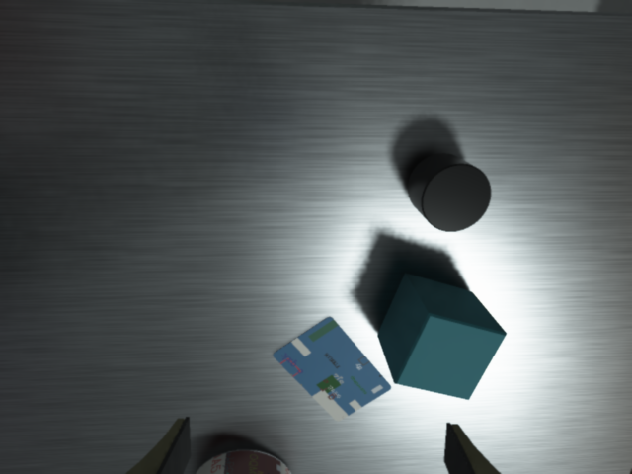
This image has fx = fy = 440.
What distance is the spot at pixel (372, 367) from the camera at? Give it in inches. 13.2 inches
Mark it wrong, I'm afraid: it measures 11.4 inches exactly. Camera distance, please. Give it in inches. 11.4 inches
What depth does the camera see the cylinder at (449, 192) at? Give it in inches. 8.6 inches
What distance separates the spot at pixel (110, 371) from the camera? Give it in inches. 10.8 inches
